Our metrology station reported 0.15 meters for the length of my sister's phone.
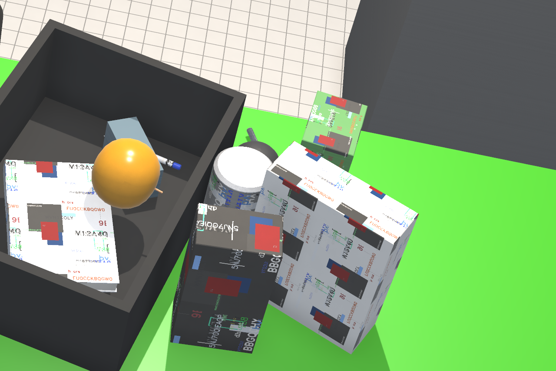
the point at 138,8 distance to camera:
3.4 meters
